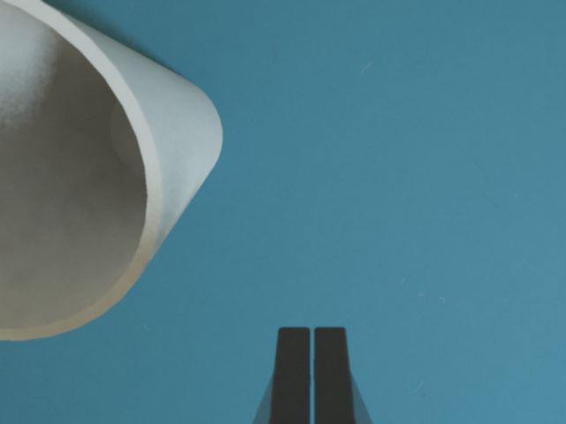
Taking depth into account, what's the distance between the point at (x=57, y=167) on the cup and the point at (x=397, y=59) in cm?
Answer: 14.5
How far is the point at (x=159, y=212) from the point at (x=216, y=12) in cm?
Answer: 12.4
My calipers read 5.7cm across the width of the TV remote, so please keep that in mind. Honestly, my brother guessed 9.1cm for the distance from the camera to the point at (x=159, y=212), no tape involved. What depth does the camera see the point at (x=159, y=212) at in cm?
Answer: 8.5
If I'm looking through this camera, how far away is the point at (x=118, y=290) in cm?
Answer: 9.1
